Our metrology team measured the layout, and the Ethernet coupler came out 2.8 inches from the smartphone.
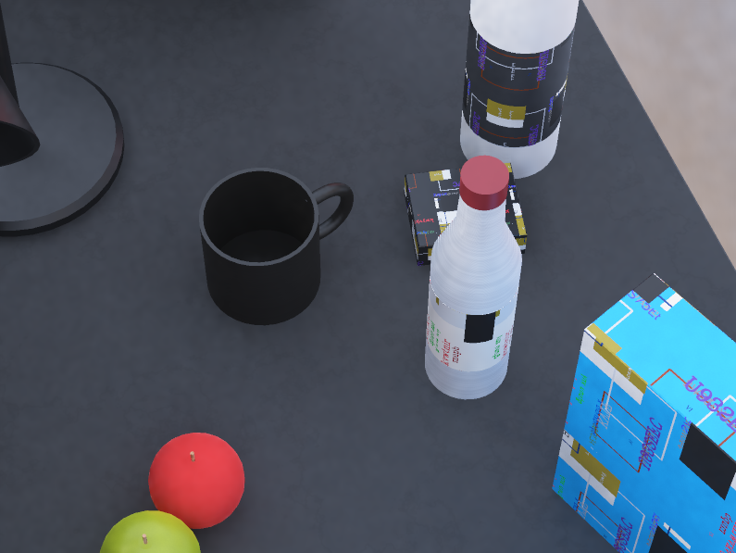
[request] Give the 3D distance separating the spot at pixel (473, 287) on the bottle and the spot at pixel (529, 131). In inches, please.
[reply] 9
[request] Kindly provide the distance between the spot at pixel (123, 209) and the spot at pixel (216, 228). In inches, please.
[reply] 4
